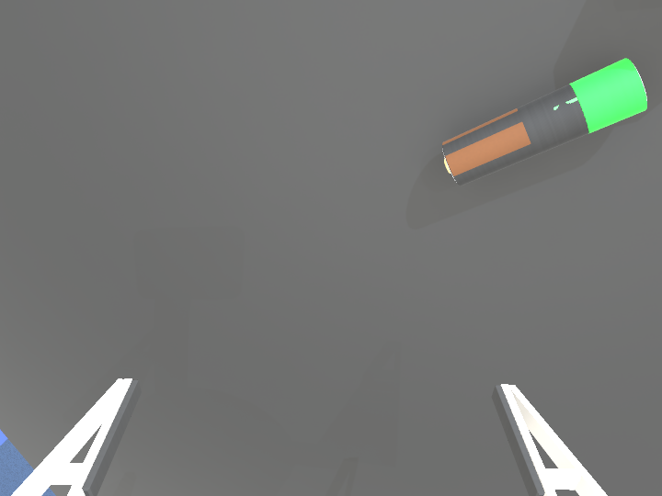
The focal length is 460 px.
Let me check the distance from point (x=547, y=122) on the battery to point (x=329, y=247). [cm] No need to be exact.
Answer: Around 8cm.
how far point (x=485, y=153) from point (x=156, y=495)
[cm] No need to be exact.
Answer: Around 29cm.
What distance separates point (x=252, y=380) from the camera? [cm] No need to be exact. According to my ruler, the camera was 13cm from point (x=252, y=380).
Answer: 13cm.
